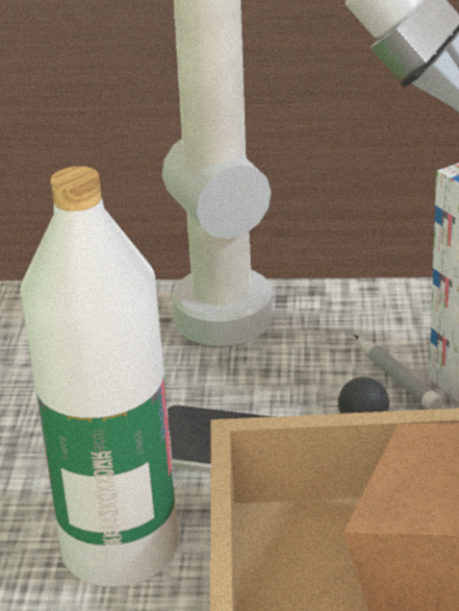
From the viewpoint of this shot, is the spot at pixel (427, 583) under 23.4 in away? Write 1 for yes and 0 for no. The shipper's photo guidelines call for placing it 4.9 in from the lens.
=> 0
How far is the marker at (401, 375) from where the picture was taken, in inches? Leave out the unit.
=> 44.3
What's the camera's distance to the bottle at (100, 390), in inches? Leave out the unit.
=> 33.8
